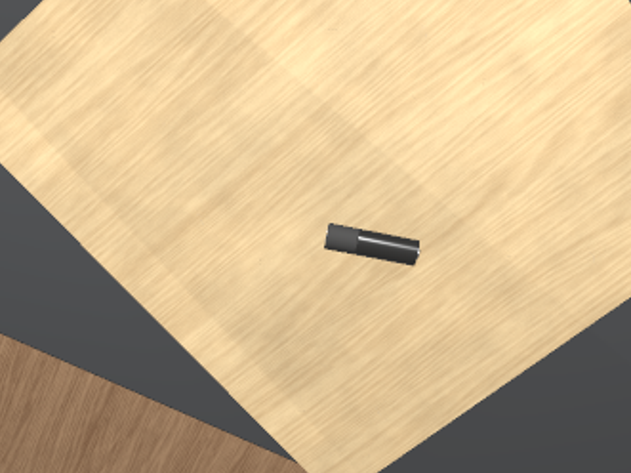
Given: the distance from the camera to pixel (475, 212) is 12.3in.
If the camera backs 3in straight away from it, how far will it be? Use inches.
15.3
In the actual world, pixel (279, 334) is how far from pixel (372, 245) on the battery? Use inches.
2.7
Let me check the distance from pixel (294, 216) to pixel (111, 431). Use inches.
42.4
